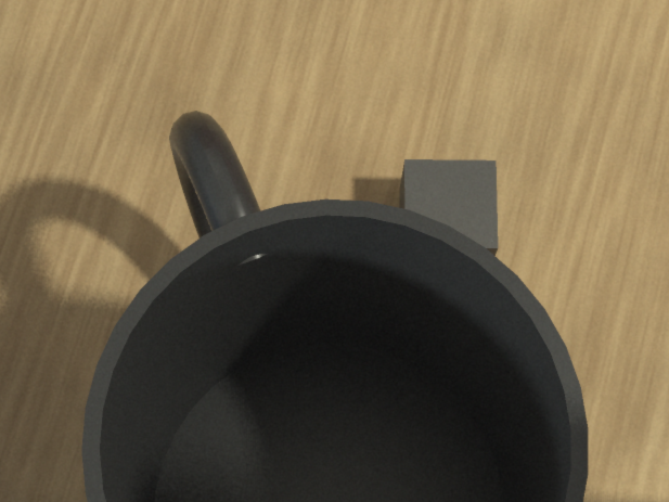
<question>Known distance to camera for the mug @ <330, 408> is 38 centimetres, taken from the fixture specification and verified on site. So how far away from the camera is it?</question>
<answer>38 centimetres</answer>
